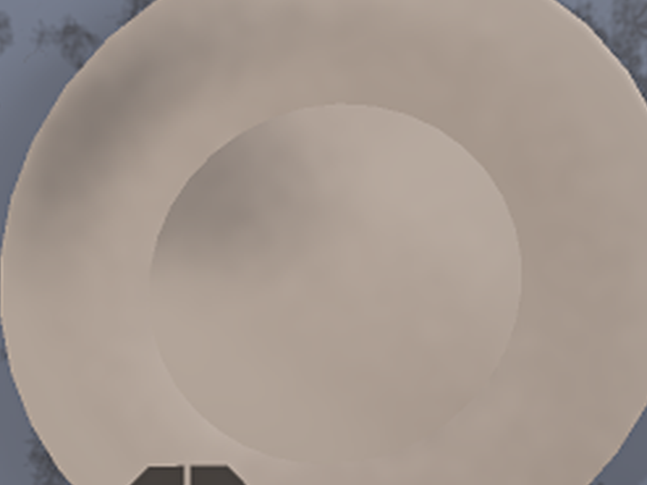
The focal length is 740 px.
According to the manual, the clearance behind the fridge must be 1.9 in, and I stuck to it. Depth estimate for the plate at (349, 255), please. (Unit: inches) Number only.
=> 10.7
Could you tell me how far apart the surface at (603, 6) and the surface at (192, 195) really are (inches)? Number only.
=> 6.1
